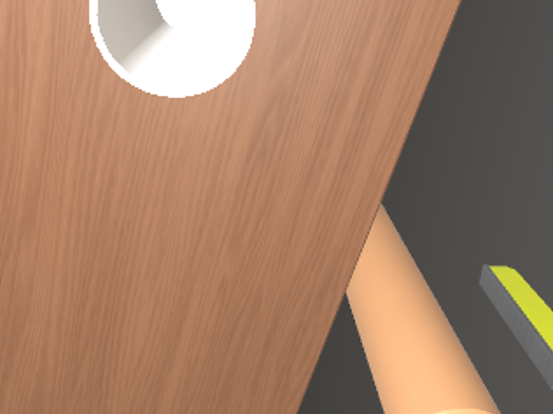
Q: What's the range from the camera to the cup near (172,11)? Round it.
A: Looks like 28 centimeters.
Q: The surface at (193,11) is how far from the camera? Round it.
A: I'd estimate 28 centimeters.
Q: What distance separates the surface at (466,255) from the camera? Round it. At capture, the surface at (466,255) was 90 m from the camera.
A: 90 m can't be right. It looks like about 90 centimeters.
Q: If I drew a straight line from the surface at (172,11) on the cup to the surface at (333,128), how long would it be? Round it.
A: About 12 centimeters apart.
